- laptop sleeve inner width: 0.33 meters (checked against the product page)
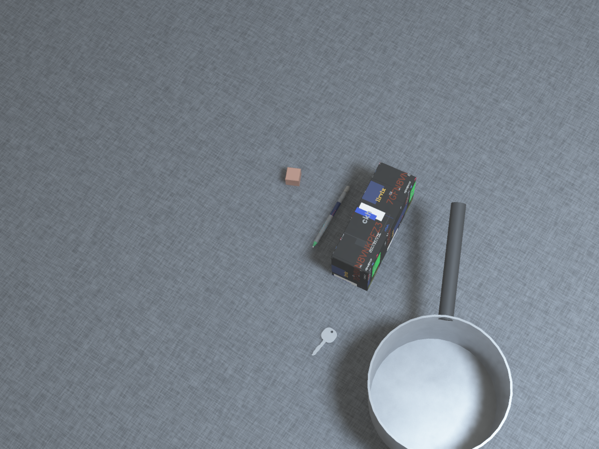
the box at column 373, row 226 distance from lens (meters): 1.44
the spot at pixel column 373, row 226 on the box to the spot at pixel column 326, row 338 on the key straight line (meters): 0.19
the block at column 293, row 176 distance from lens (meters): 1.55
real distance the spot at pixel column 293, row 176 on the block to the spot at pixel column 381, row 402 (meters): 0.39
